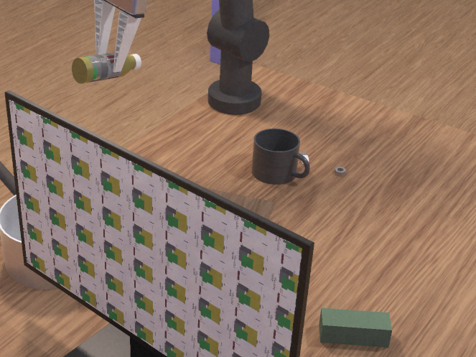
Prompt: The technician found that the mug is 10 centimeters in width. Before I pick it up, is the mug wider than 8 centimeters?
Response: yes

